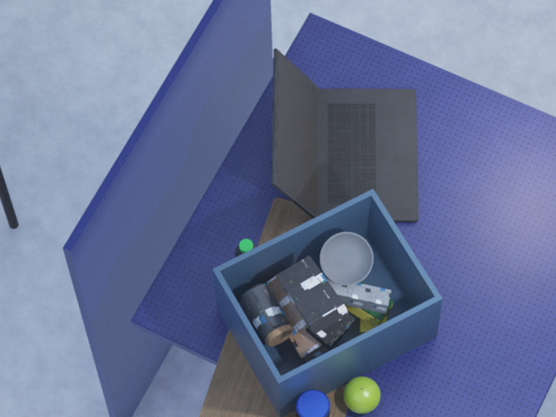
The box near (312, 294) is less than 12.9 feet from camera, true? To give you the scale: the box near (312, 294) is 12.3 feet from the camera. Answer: Yep
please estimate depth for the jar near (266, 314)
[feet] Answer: Around 12.5 feet
